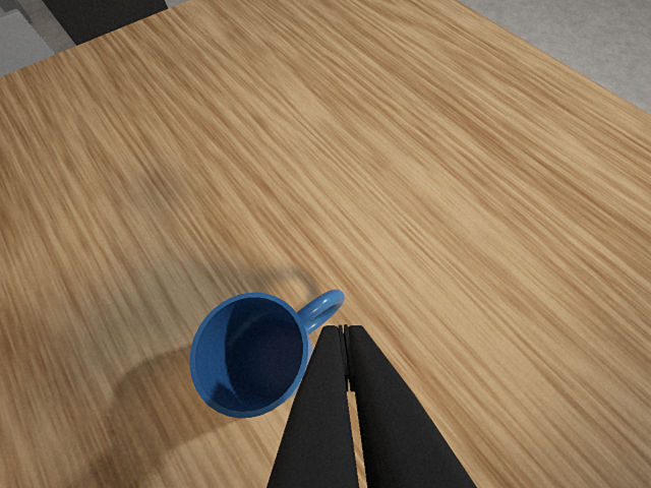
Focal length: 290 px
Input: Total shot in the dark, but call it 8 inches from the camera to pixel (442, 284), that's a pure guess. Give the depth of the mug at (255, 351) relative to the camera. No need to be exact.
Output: 10 inches
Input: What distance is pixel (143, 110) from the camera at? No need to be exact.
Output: 14 inches
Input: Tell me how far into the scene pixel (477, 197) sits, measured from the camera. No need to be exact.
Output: 12 inches
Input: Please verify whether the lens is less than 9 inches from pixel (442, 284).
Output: no
